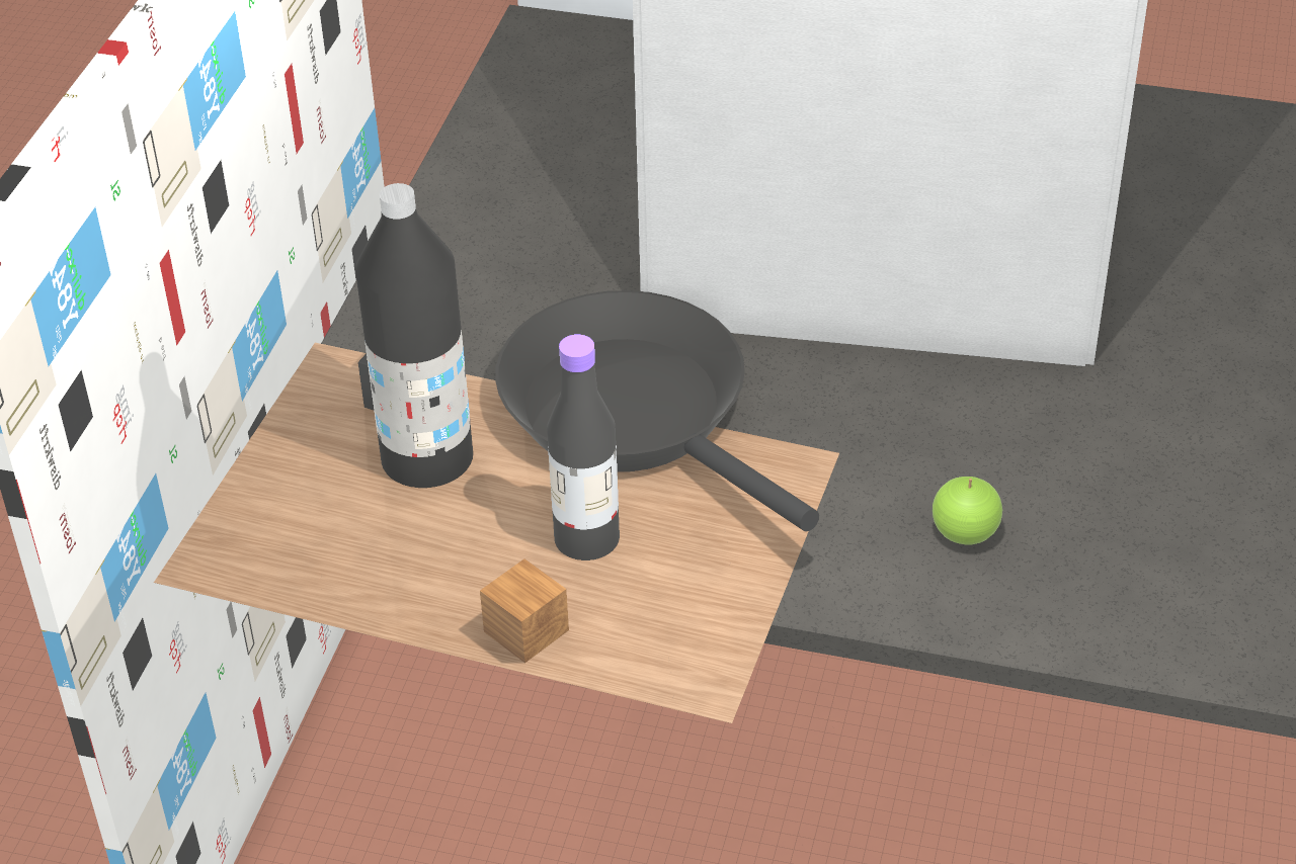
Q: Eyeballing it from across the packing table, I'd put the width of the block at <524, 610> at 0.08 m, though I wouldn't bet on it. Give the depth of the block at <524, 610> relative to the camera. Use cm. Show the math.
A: Physical size ≈ 7.9 cm
Opposite edges: (490, 636), (559, 583)
Size in the image = √((559 − 490)² + (636 − 583)²) = 87 px
Focal length ≈ 2310 px
Distance from the camera = focal length × physical size / size in the image = 2310 × 7.9 / 87 = 209.8 cm
